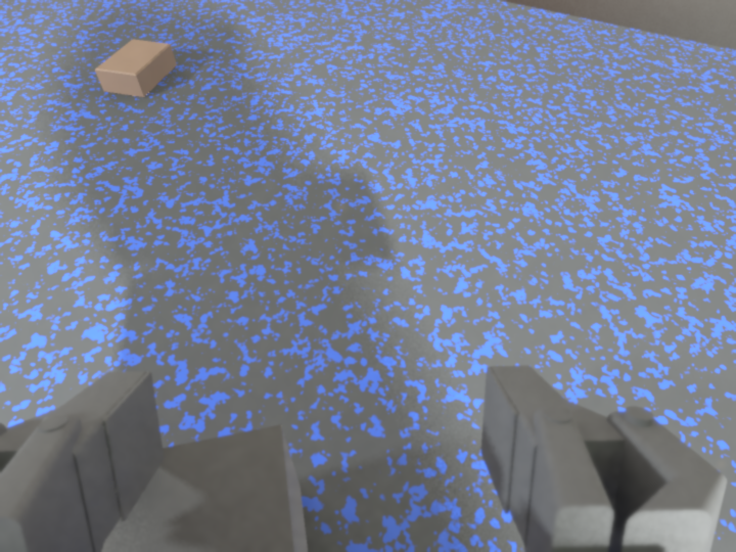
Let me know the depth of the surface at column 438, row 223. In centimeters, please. About 25.8 centimeters
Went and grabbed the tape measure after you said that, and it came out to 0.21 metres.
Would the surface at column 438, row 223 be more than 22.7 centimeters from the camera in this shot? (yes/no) No
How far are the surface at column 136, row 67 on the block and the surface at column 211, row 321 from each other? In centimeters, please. About 18.1 centimeters
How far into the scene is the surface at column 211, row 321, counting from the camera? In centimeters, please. About 17.3 centimeters
